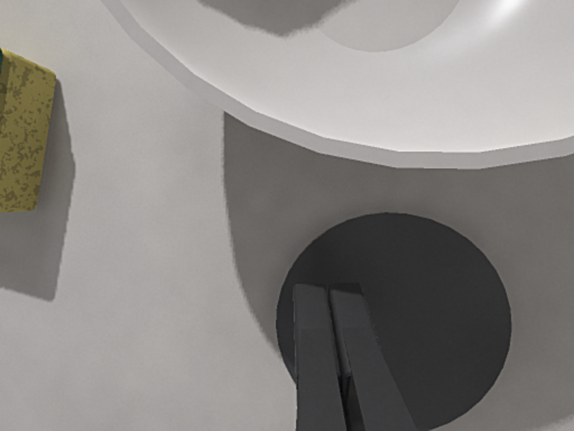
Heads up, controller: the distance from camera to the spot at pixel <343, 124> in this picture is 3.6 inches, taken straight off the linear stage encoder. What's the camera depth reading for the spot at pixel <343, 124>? Depth: 3.6 inches.
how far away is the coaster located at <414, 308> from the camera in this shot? That's 4.8 inches.
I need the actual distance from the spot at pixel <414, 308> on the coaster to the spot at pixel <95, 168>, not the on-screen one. Straight line: 6 inches.
